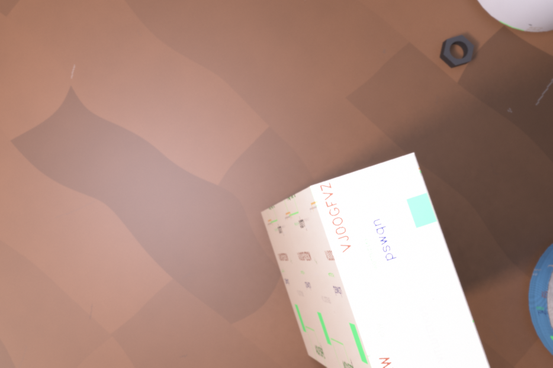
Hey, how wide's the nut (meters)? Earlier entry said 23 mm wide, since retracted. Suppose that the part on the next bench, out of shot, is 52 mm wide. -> 0.019 metres
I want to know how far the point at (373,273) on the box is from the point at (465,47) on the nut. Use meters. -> 0.243 metres
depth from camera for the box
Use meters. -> 0.347 metres
